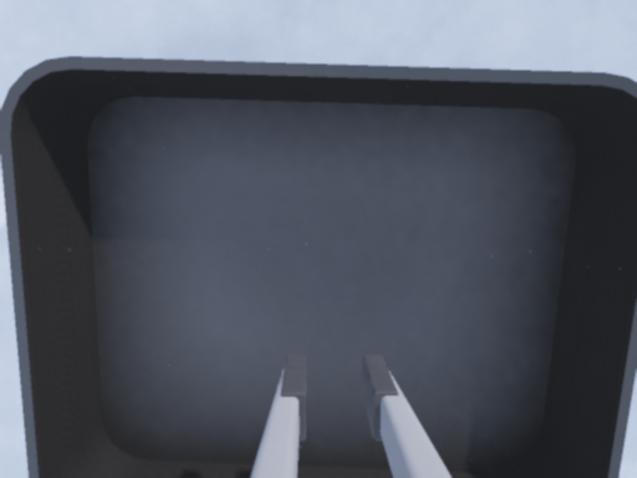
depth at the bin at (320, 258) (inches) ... 9
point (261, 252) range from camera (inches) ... 9
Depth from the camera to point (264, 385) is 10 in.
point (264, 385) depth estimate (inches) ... 10
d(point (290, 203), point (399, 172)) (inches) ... 3
